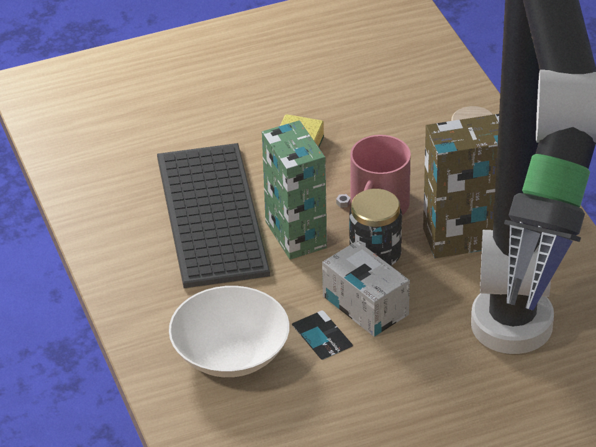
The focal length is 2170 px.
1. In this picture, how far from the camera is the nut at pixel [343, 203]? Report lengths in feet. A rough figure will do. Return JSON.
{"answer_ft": 11}
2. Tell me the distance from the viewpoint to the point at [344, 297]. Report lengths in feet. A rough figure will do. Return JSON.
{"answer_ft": 10}
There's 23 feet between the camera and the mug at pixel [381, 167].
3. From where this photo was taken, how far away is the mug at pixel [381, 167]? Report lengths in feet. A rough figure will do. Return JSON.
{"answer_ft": 23}
